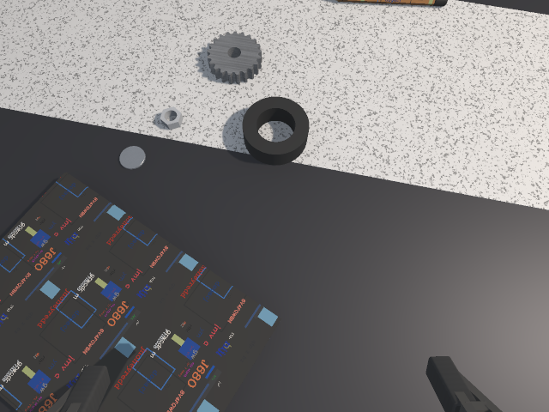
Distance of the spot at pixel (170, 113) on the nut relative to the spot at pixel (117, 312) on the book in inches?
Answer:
6.6 inches.
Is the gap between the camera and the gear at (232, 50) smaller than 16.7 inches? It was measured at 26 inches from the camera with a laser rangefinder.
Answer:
No.
